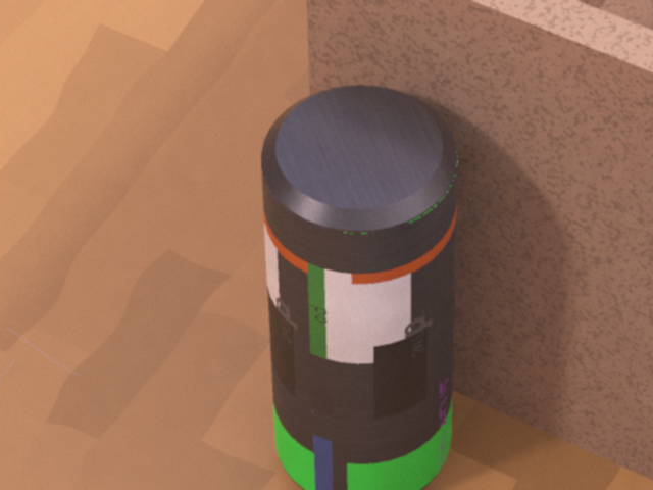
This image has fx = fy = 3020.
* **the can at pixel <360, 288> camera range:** 32.1 inches
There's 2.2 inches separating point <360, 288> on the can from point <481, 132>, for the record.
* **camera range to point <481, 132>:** 32.3 inches
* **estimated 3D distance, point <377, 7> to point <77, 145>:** 7.9 inches
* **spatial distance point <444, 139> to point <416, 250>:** 1.2 inches
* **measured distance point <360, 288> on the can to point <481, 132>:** 2.2 inches
